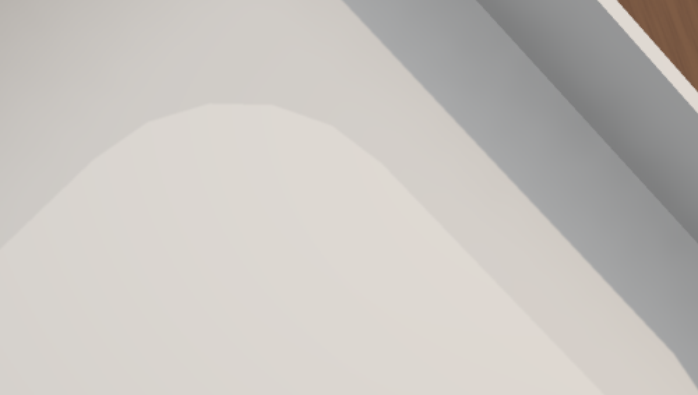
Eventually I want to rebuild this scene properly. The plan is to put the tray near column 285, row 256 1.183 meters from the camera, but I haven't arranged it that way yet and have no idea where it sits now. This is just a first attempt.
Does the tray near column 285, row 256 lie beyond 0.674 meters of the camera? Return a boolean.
False
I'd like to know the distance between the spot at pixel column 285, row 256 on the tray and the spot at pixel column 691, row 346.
0.107 meters
